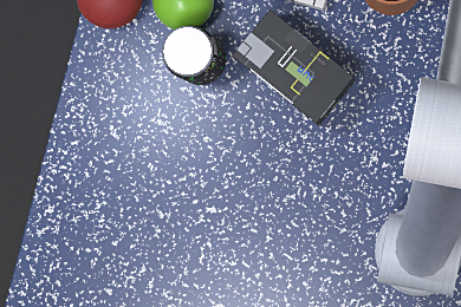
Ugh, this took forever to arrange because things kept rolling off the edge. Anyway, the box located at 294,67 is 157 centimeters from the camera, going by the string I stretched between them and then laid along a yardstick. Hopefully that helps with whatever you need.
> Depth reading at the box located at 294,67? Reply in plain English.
The z-distance from the camera to the box located at 294,67 is 157 centimeters.
